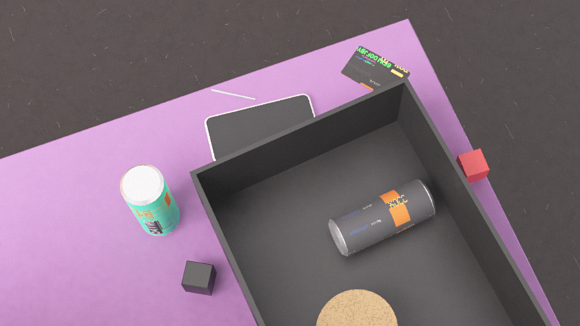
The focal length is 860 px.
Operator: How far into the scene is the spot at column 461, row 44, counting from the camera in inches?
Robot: 89.5
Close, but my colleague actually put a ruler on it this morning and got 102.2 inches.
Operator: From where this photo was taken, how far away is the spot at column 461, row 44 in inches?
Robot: 102.2
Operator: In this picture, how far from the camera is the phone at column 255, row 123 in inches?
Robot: 54.2
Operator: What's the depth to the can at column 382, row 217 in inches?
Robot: 49.4
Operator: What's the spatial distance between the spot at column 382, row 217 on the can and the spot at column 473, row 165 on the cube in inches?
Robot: 6.7
